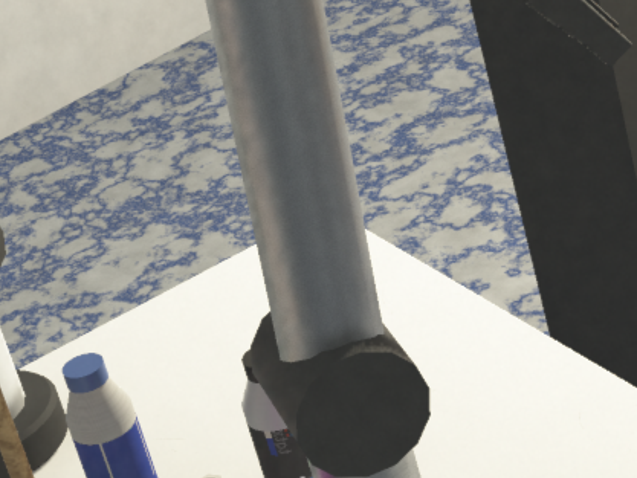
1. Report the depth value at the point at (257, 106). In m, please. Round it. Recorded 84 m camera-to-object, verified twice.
I think there's been a mix-up: it looks like 1.4 m, not 84 m.
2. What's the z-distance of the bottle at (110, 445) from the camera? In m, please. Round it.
About 1.7 m.
